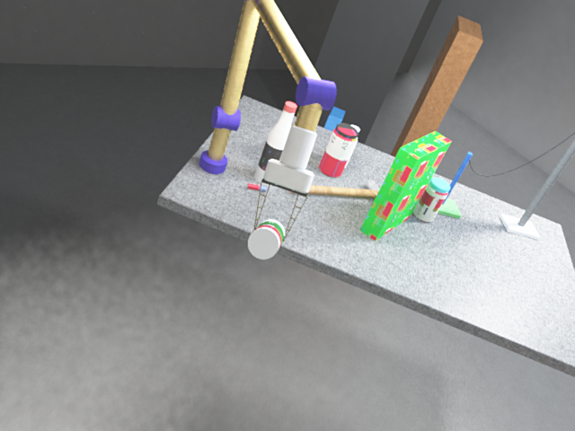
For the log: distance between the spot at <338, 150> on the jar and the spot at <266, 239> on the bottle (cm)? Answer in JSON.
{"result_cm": 67.8}

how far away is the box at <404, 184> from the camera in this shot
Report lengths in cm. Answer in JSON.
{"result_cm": 148.2}

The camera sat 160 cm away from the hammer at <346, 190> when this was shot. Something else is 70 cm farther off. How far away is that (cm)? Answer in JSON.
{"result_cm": 230}

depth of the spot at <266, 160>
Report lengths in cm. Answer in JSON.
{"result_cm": 150.1}

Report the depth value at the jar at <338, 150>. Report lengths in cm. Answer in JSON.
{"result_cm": 162.5}

